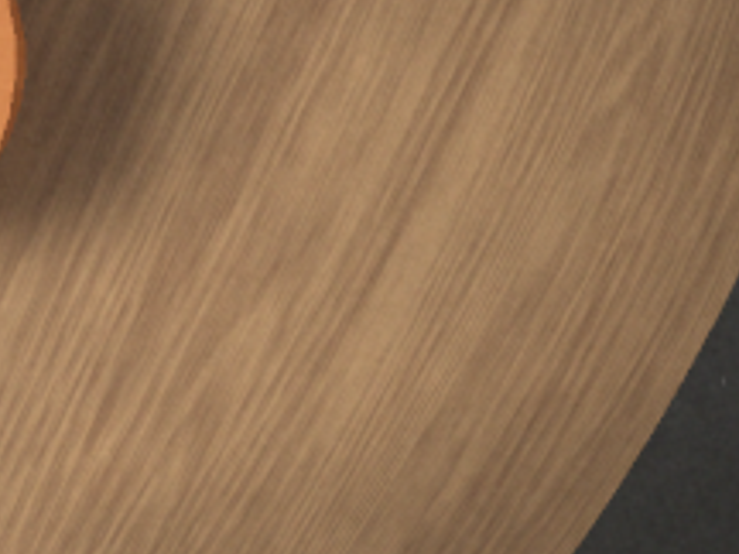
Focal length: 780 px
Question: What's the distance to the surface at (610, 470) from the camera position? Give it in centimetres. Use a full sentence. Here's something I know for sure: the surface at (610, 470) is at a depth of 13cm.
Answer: The surface at (610, 470) has a depth from the camera of 13cm.

